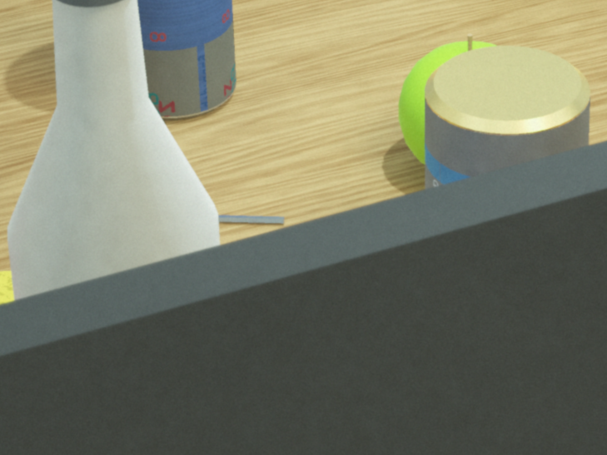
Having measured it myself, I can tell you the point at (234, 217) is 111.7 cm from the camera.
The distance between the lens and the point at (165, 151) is 80.7 cm.
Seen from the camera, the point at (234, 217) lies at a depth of 111.7 cm.
